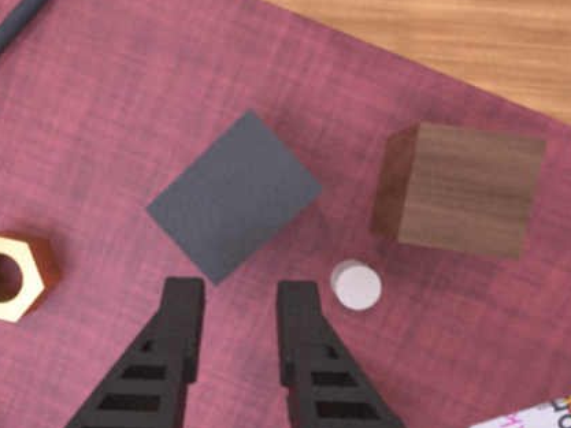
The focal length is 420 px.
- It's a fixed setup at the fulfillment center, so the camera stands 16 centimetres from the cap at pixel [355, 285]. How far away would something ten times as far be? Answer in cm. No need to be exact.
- 160 centimetres
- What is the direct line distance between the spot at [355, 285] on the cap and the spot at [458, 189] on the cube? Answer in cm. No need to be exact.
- 5 centimetres
